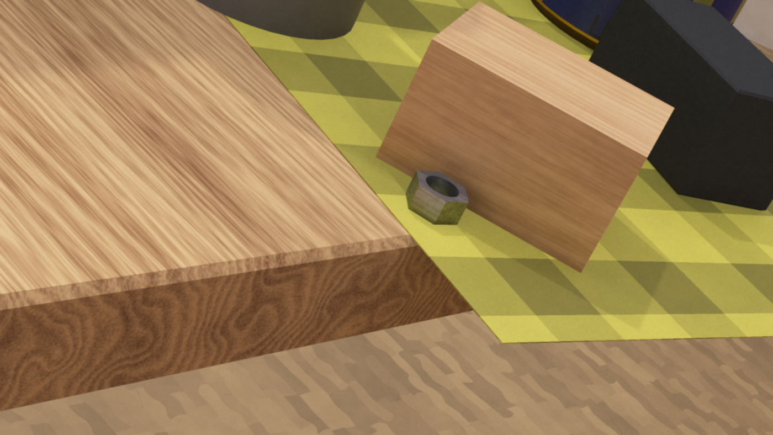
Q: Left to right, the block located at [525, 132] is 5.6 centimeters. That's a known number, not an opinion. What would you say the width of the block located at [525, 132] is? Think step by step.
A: Actual size ≈ 5.6 cm (as stated)
So the width is 5.6 cm.
